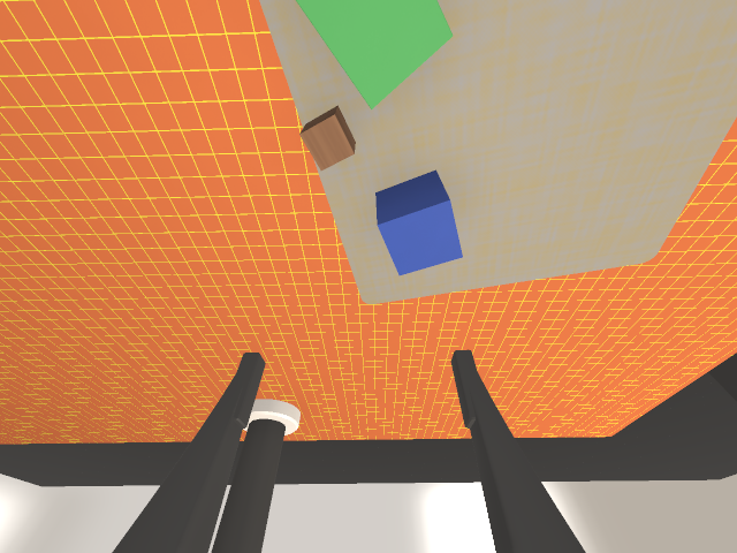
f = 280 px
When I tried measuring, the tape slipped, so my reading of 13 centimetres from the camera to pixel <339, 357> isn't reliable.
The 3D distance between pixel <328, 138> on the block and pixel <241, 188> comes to 8 centimetres.
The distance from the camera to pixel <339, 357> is 34 centimetres.
